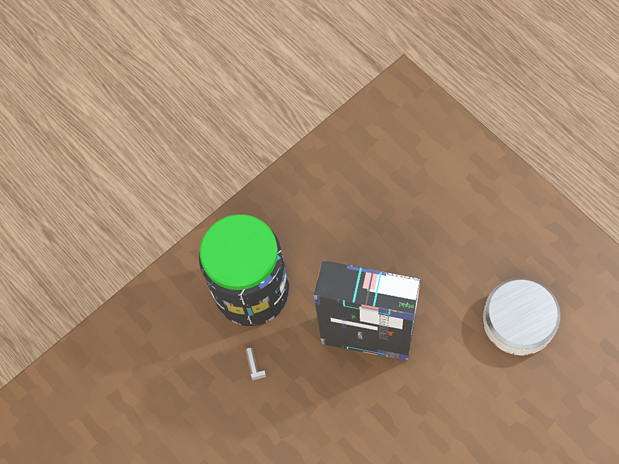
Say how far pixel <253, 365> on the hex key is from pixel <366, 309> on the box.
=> 20.4 cm
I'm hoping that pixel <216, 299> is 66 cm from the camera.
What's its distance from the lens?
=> 113.7 cm
